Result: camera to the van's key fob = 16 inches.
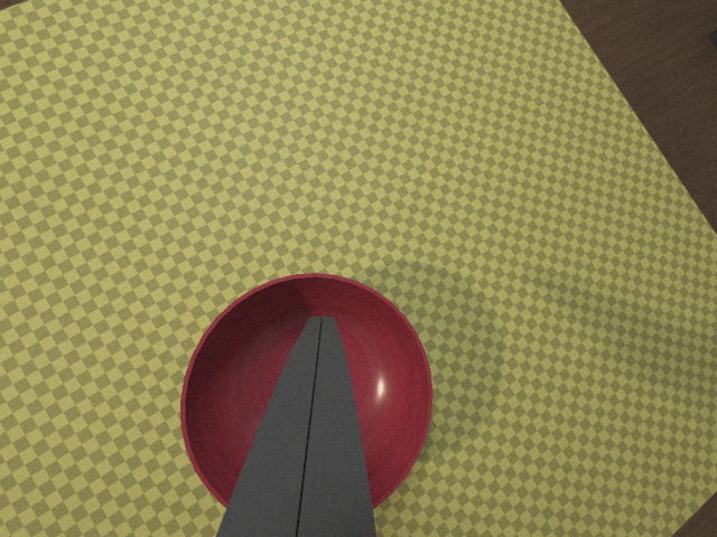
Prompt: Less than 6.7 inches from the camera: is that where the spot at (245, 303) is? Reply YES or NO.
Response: NO

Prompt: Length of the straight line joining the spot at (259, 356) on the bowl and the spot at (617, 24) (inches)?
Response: Approx. 89.5 inches

